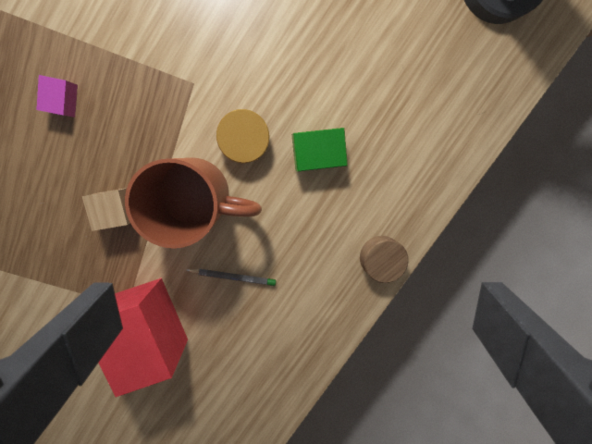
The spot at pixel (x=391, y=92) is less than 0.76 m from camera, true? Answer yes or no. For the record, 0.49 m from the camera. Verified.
yes
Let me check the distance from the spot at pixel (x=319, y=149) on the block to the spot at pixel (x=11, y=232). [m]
0.43 m
